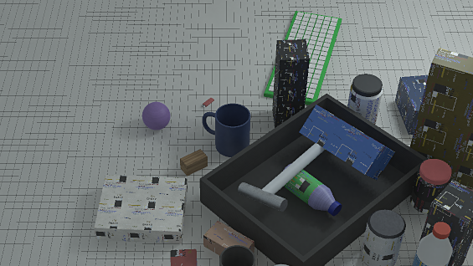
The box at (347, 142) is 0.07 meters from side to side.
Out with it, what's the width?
0.07 meters
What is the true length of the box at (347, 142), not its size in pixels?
About 0.2 meters
